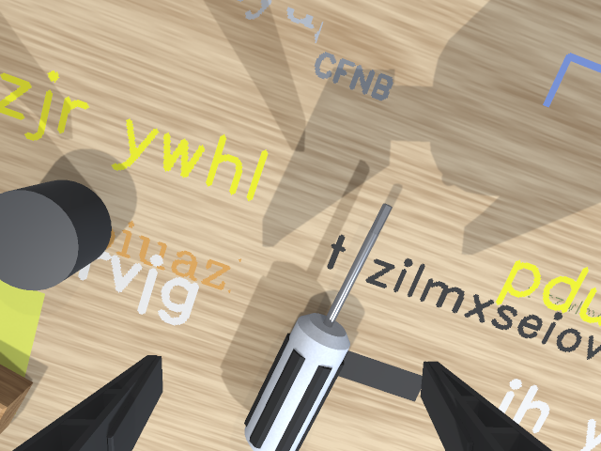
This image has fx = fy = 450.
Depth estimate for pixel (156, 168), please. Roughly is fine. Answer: 15 cm
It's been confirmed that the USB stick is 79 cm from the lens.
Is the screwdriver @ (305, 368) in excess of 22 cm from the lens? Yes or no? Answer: No
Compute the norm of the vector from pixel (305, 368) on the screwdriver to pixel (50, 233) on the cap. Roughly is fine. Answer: 9 cm
